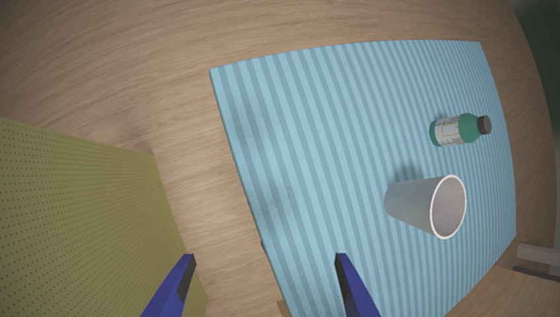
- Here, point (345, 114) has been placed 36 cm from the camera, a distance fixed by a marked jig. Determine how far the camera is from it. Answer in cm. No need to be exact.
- 36 cm.
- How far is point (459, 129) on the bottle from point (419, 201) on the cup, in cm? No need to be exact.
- 17 cm.
